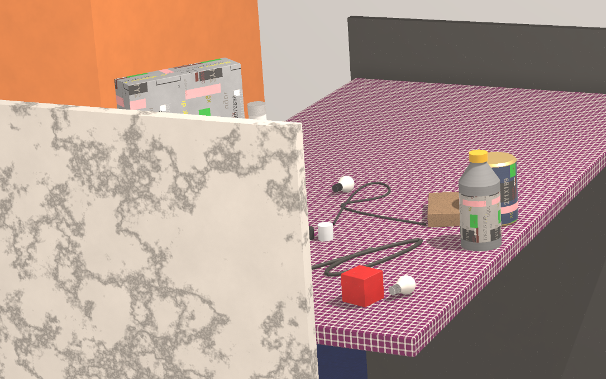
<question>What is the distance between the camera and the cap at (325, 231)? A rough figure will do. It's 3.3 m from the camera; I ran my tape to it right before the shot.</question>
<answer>3.3 m.</answer>
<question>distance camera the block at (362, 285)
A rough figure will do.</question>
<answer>3 m.</answer>
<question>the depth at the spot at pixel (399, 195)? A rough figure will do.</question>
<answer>3.5 m.</answer>
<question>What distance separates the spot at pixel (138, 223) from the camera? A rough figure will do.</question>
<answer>2.5 m.</answer>
